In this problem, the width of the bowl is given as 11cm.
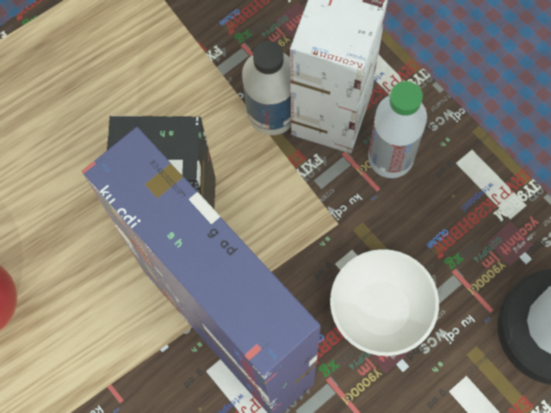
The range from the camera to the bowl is 101.8cm.
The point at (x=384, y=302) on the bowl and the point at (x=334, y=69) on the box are 26.7cm apart.
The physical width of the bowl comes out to 11cm.
